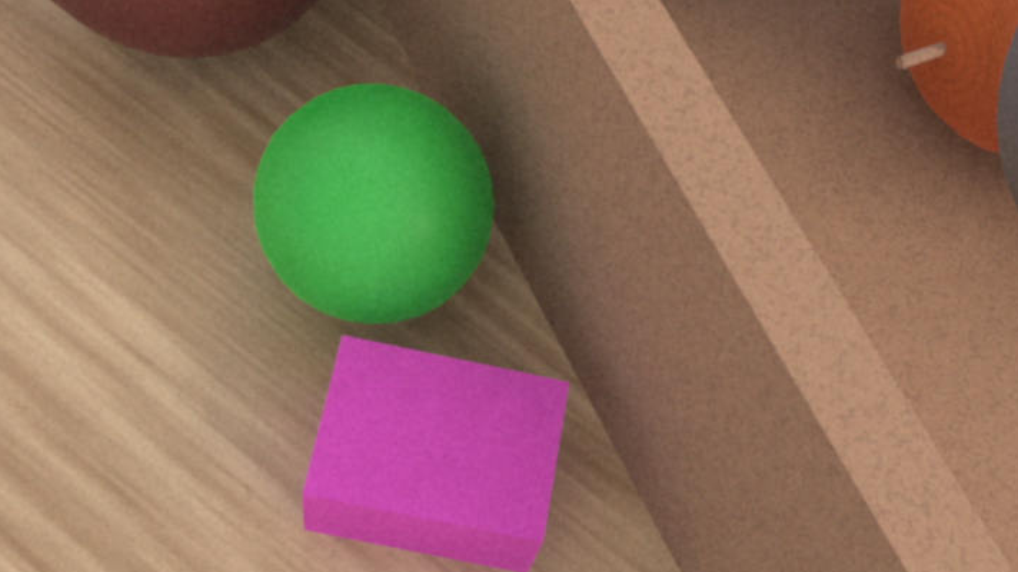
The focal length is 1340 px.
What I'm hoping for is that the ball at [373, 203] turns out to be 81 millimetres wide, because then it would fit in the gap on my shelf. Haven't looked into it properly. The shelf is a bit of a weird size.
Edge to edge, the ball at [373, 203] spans 41 millimetres.
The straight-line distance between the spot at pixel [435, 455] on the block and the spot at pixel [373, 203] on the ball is 43 millimetres.
